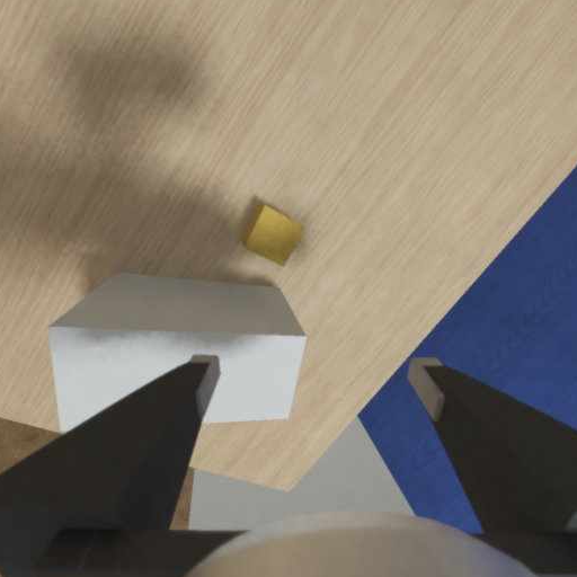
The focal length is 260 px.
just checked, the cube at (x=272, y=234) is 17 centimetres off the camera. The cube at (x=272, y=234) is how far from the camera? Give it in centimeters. 17 centimetres
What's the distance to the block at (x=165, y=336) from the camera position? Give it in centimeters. 12.7 centimetres
